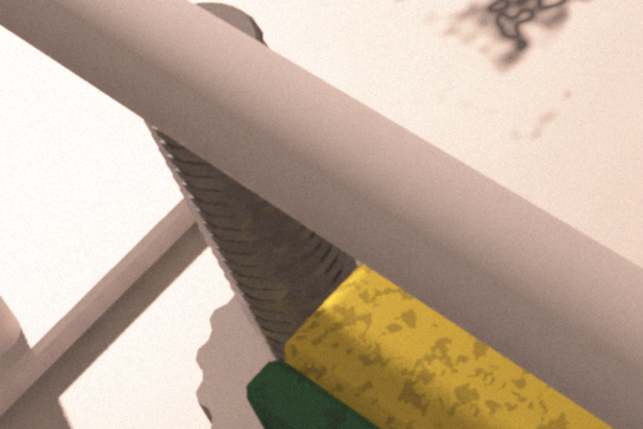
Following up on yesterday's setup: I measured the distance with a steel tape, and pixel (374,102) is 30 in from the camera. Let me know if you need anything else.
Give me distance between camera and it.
The stated value is 30 in.

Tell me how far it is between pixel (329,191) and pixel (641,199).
Straight line: 17.5 in.

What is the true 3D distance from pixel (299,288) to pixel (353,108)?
Straight line: 3.9 in.

